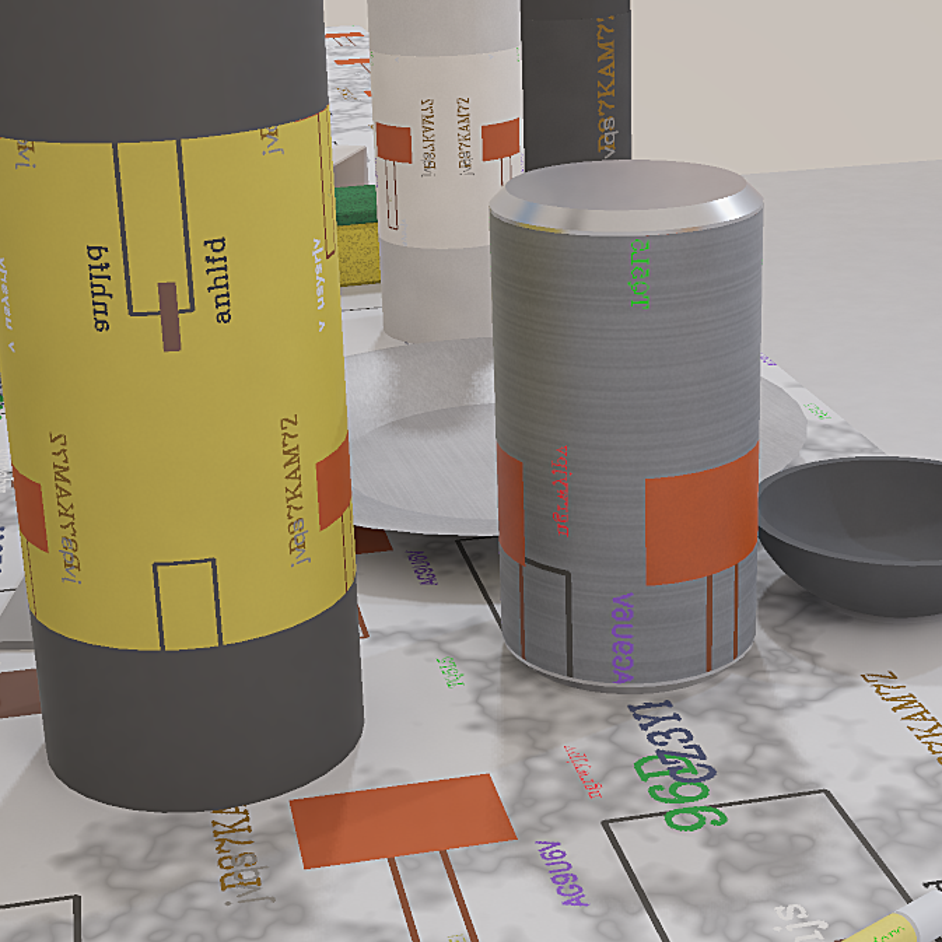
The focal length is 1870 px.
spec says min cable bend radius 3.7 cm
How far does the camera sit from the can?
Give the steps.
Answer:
True span ≈ 6.4 cm
Opposite edges: (496, 426), (759, 426)
Apparent span = 759 - 496 = 263 px
Depth = focal length × true span / apparent span = 1870 × 6.4 / 263 = 45.5 cm
